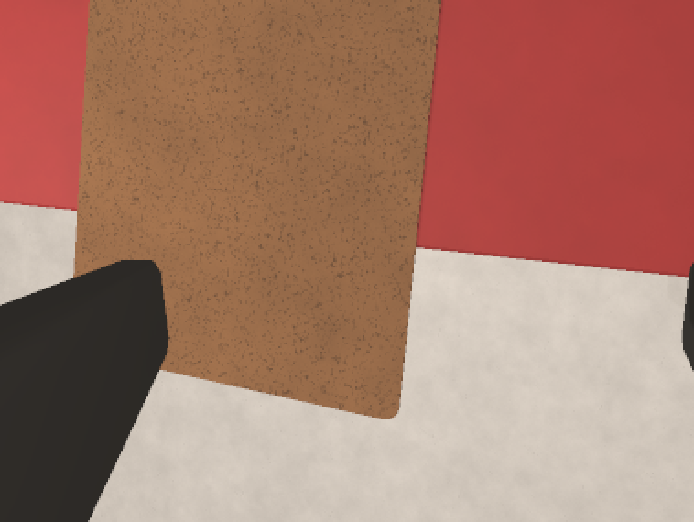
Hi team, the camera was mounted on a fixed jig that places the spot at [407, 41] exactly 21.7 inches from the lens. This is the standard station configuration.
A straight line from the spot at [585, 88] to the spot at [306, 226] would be 9.7 inches long.
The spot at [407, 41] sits 21.7 inches from the camera.
